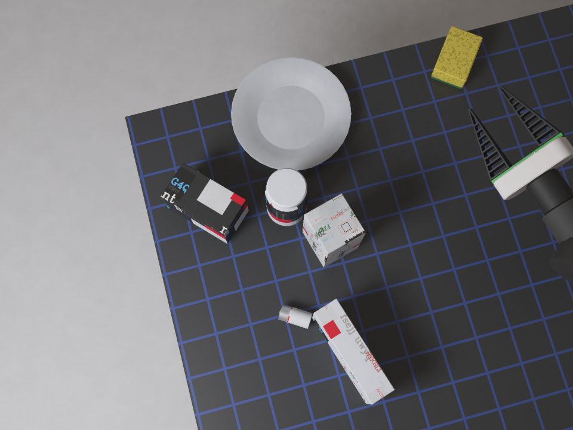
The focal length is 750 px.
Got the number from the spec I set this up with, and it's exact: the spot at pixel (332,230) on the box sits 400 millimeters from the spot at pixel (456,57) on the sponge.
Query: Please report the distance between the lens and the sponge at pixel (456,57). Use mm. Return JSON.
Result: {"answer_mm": 1285}
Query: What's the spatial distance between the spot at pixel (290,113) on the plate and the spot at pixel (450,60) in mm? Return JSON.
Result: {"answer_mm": 287}
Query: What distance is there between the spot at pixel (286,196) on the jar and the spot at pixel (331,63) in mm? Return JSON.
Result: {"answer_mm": 1022}
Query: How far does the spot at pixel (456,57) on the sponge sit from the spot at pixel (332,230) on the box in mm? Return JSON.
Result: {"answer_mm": 400}
